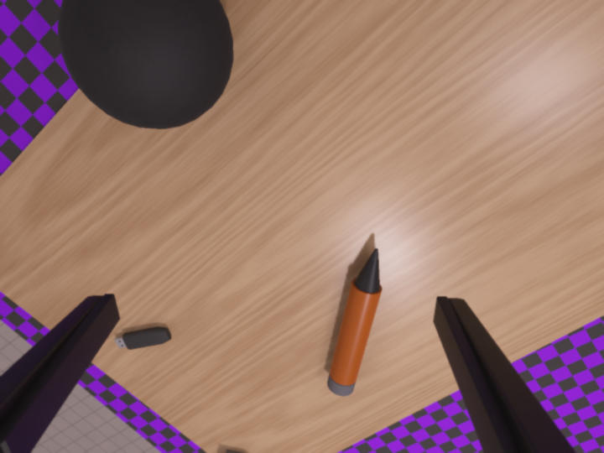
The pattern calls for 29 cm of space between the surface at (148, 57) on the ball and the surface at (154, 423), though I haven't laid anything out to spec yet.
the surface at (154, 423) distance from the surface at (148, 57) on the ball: 27 cm.
